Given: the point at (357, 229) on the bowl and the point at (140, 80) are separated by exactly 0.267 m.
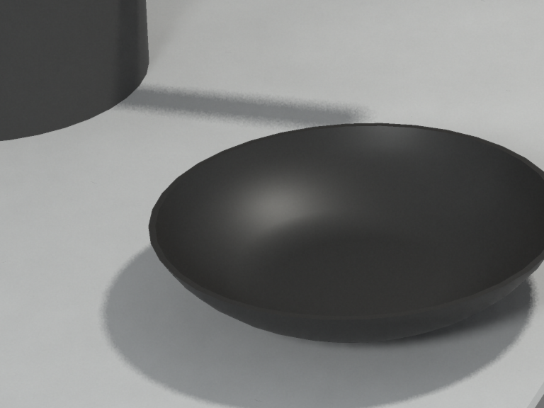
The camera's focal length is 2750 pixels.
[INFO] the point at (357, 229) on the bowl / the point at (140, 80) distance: 0.267 m
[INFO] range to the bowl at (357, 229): 1.623 m
